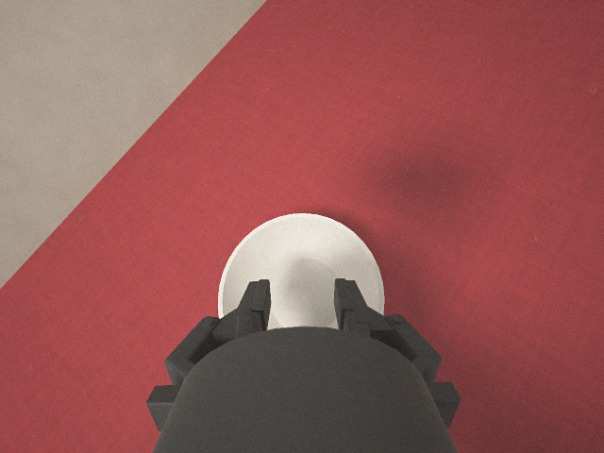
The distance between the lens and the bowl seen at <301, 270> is 18 centimeters.
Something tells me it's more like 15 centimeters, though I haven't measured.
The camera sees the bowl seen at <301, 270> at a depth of 18 centimeters.
